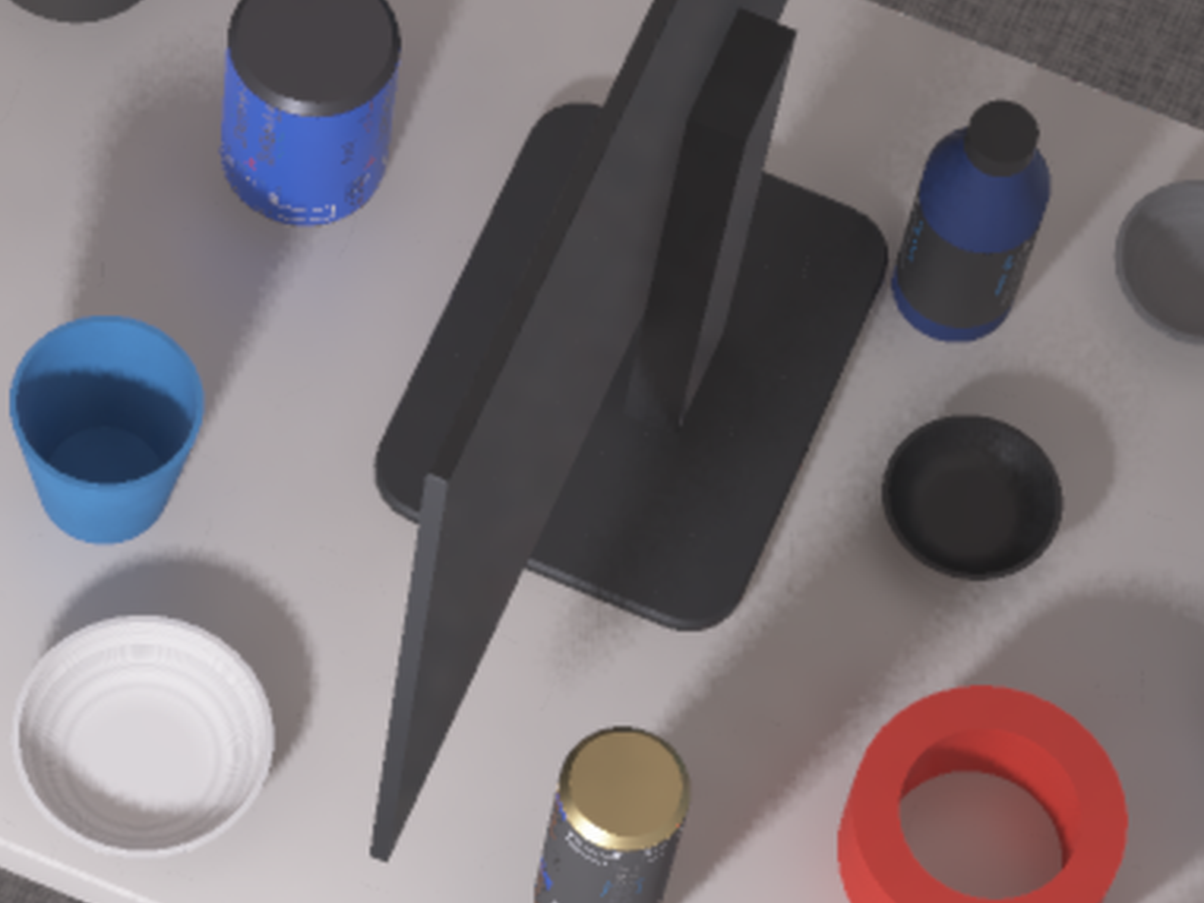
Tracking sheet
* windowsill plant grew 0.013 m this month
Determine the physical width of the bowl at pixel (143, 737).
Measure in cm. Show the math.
Distance from the camera ≈ 241.6 cm
Edge pixels: (14, 737), (270, 737)
Apparent size = 270 − 14 = 256 px
Focal length ≈ 5790 px
Real size = distance from the camera × apparent size / focal length = 241.6 × 256 / 5790 = 10.7 cm
